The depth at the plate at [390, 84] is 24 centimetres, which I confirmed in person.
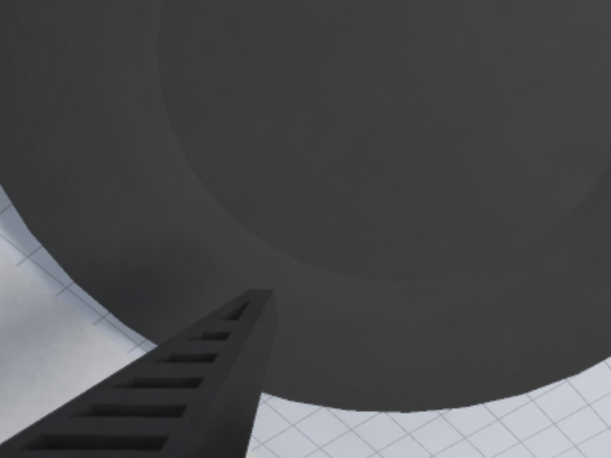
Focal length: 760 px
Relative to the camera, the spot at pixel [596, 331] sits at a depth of 27.1 centimetres.
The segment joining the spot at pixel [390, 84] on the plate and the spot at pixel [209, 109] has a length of 5.9 centimetres.
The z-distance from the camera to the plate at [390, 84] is 24 centimetres.
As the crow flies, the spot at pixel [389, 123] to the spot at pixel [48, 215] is 11.6 centimetres.
